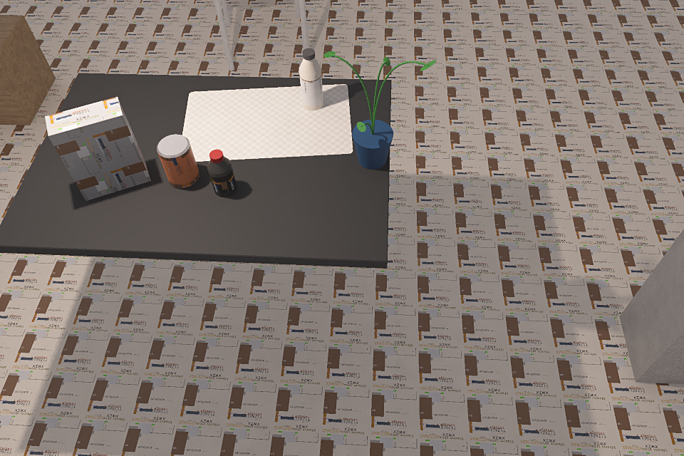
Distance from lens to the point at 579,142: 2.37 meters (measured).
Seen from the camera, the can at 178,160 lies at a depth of 1.21 meters.
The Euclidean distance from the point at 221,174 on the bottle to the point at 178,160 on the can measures 0.09 meters.
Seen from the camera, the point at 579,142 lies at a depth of 2.37 meters.
